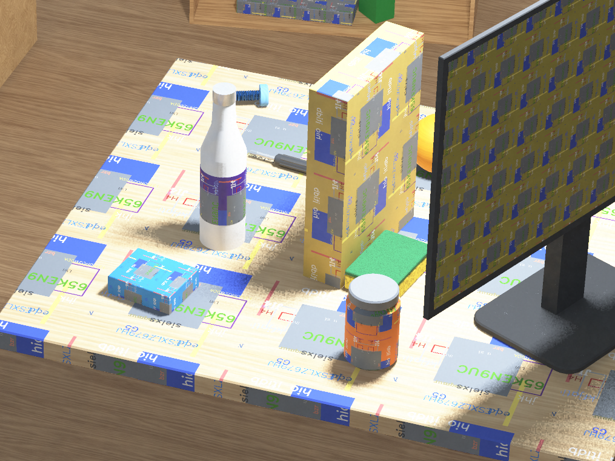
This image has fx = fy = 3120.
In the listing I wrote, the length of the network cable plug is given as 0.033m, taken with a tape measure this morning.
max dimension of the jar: 0.12m
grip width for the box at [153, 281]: 0.1m
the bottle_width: 0.06m
